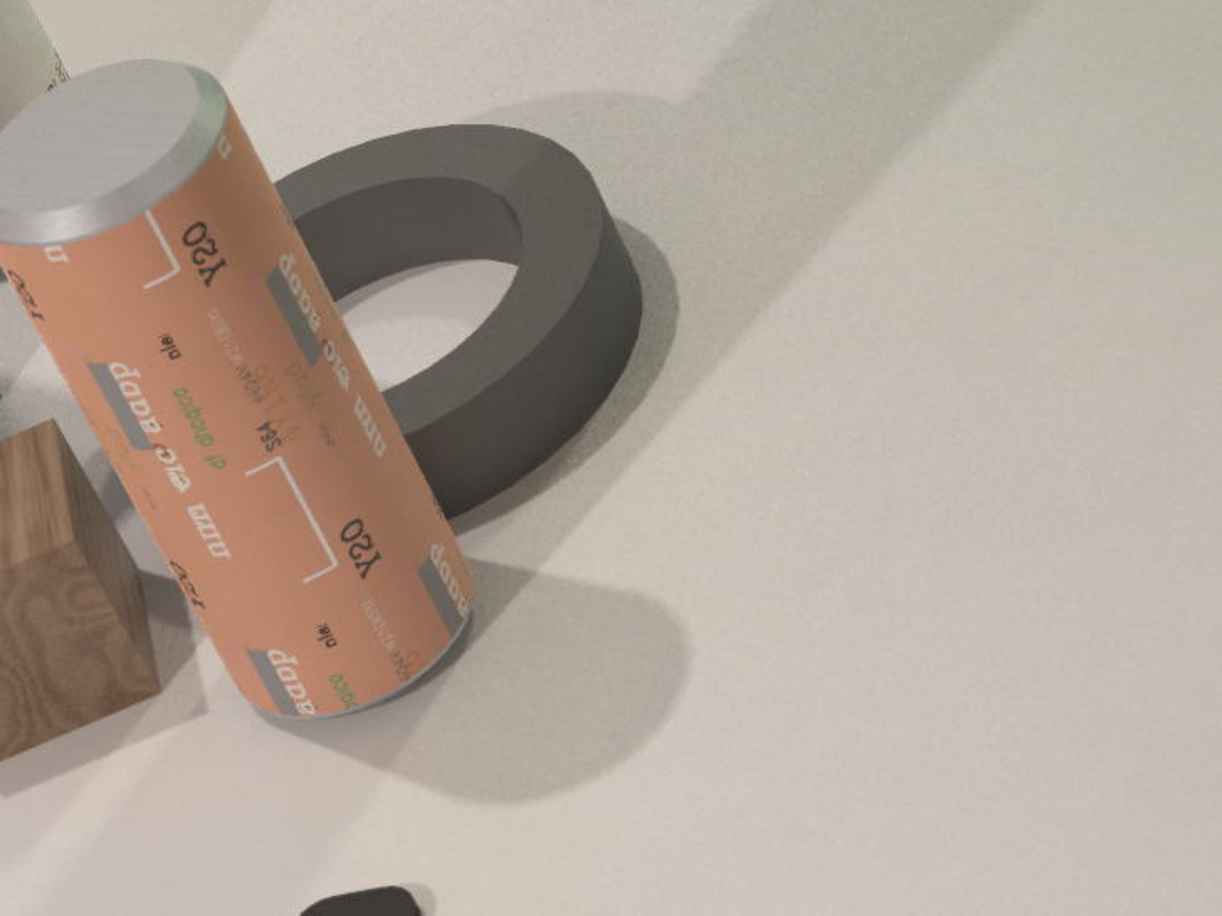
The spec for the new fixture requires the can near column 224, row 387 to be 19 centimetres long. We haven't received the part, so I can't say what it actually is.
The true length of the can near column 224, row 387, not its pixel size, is 14 centimetres.
